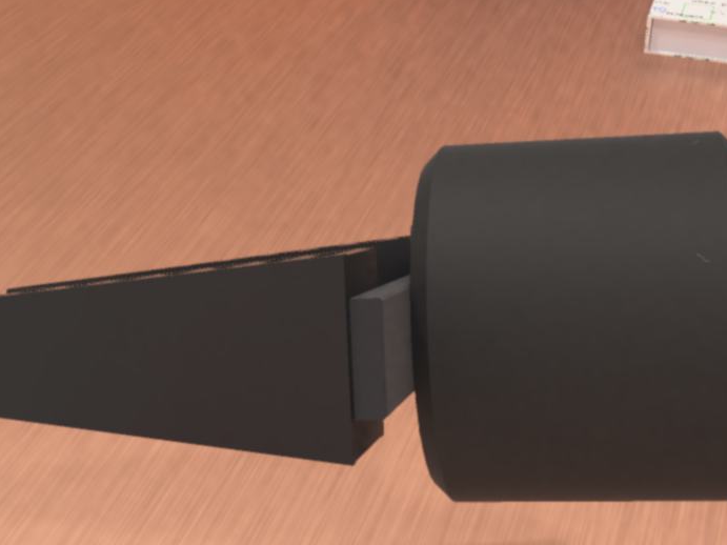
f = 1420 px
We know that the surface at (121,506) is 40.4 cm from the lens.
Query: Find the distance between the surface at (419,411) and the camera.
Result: 27 cm
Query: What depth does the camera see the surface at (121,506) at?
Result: 40.4 cm
